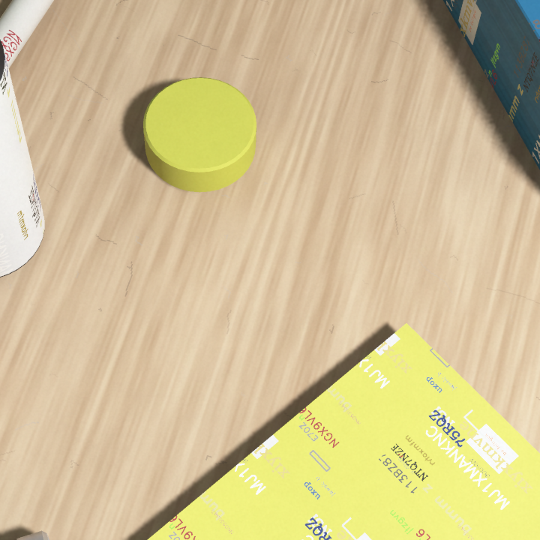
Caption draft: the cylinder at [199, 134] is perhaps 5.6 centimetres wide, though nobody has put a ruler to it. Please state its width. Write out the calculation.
Distance from the camera ≈ 62.0 cm
Endpoints: (144, 134), (256, 134)
Apparent size = 256 − 144 = 112 px
Focal length ≈ 1350 px
True size = distance from the camera × apparent size / focal length = 62.0 × 112 / 1350 = 5.1 cm
